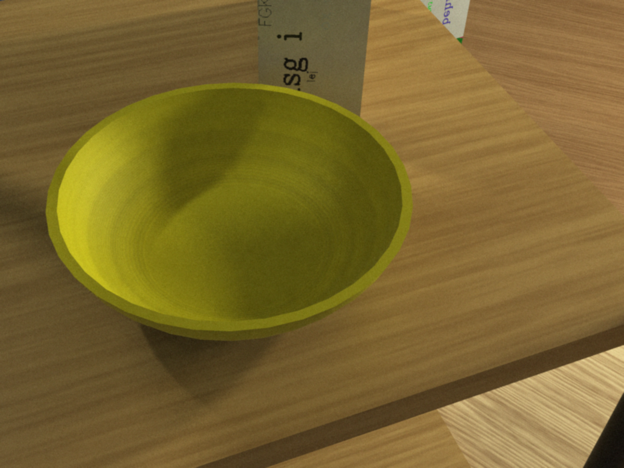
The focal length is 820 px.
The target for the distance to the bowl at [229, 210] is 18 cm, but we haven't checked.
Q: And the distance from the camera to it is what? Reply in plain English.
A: Depth: 26.4 cm.
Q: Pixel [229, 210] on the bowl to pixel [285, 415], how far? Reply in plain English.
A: About 7.6 cm, straight-line.
